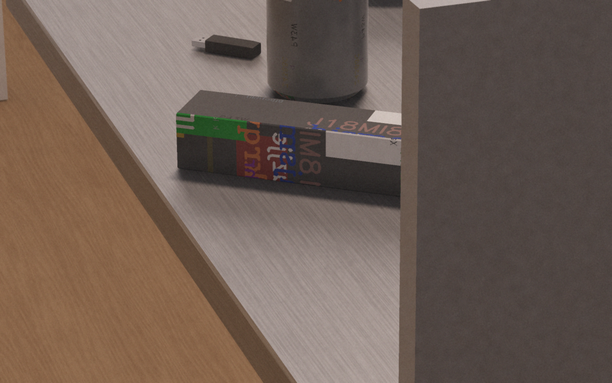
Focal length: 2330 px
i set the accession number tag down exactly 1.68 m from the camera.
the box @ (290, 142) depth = 1.51 m
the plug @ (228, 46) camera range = 1.74 m
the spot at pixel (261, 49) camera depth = 1.76 m
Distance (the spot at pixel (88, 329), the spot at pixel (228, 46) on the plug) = 1.3 m
